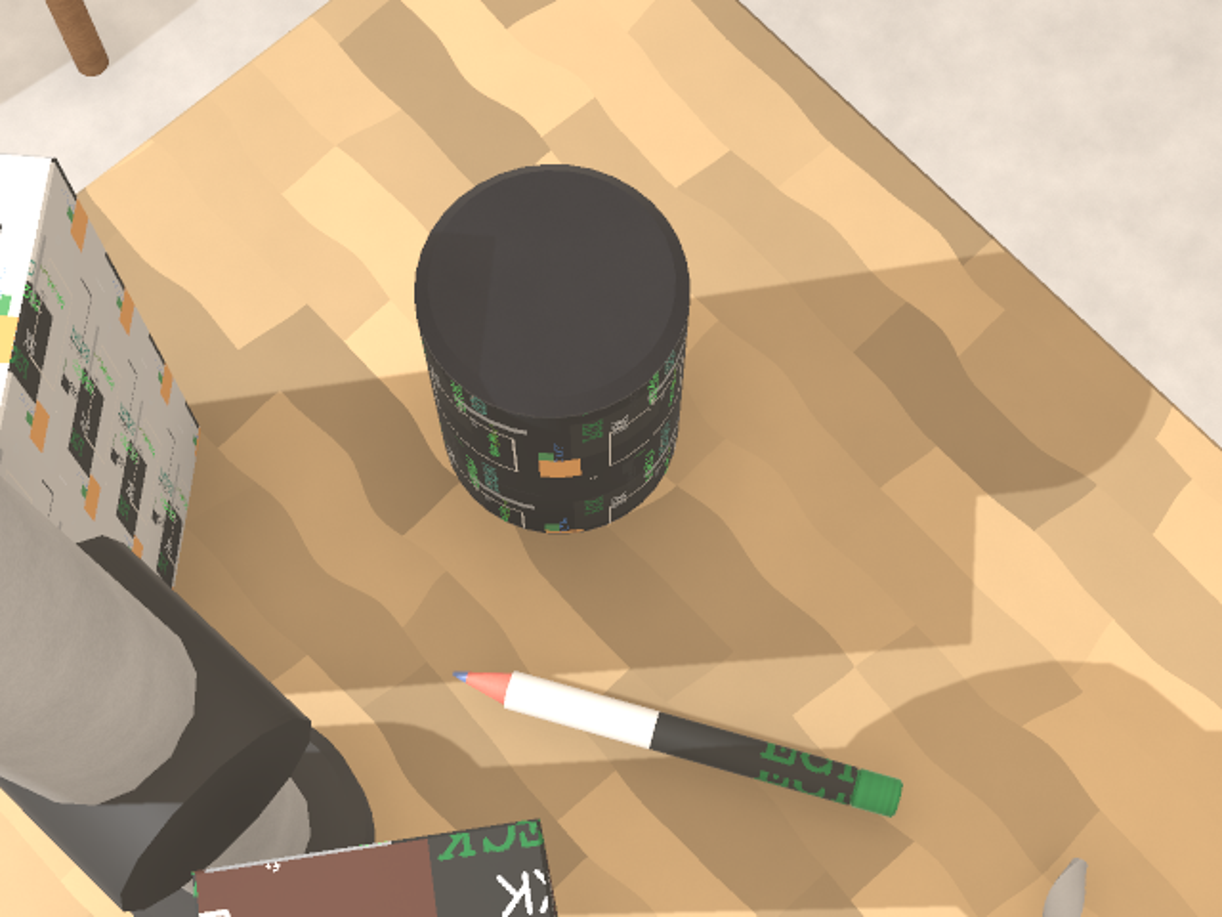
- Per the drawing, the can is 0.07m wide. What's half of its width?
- 0.035m.
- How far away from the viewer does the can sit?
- About 0.54m.
